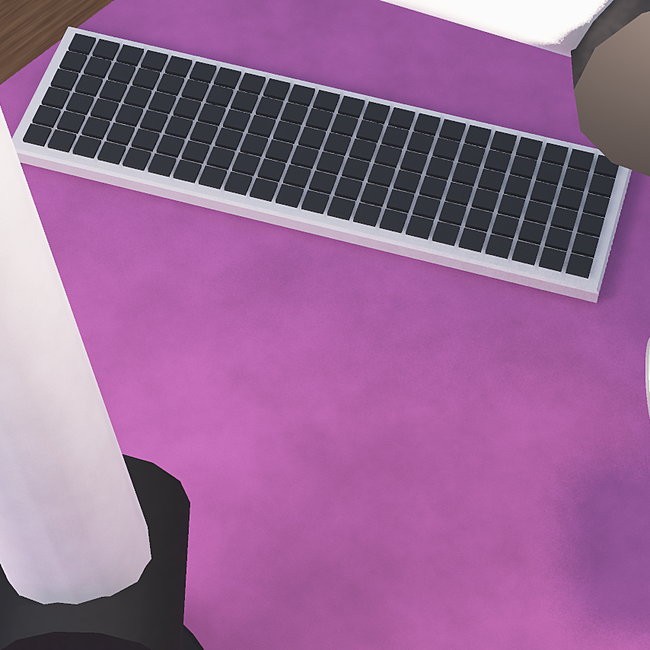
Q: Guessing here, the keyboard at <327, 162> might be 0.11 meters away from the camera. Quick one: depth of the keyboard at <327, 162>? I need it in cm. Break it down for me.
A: Actual span ≈ 43.3 cm
Edge pixels: (36, 89), (615, 230)
Span in the image = √((615 - 36)² + (230 - 89)²) = 596 px
Focal length ≈ 2140 px
Distance = focal length × actual span / span in the image = 2140 × 43.3 / 596 = 155.5 cm
